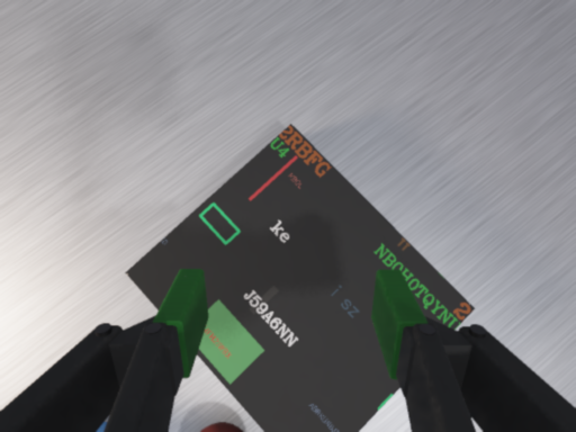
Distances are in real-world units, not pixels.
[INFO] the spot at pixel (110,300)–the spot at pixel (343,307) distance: 15.5 centimeters
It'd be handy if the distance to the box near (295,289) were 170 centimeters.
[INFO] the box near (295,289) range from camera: 21.8 centimeters
